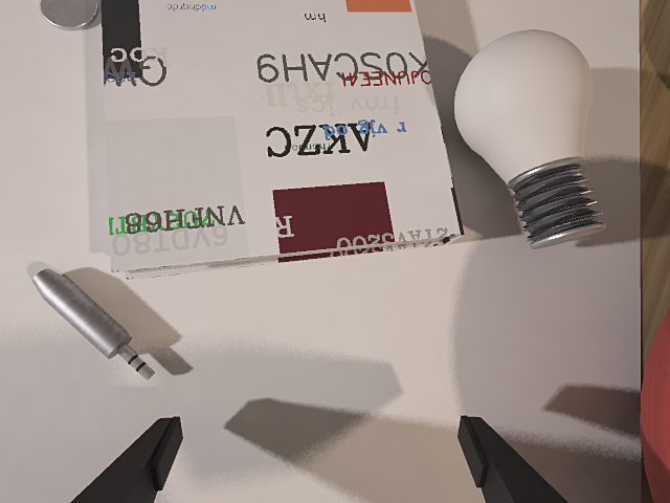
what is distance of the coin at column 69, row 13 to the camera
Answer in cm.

The coin at column 69, row 13 sits about 16.1 cm away.

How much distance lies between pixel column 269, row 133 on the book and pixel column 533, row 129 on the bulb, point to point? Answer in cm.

approx 9 cm

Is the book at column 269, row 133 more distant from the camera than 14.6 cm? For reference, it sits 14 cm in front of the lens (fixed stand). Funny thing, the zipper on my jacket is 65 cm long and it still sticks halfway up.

nope

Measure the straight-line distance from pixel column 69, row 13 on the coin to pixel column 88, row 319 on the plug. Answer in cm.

Straight line: 11.3 cm.

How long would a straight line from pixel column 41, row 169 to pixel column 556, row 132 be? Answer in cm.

Straight line: 16.9 cm.

